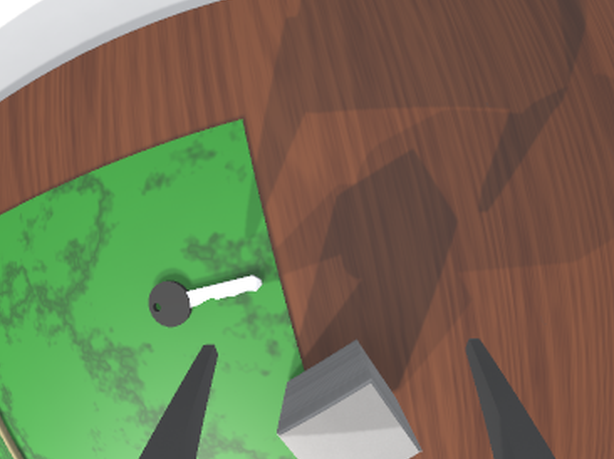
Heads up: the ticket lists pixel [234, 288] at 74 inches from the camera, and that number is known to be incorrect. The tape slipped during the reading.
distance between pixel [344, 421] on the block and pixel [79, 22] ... 23 inches
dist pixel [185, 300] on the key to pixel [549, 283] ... 7 inches
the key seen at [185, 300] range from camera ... 6 inches
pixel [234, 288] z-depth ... 6 inches
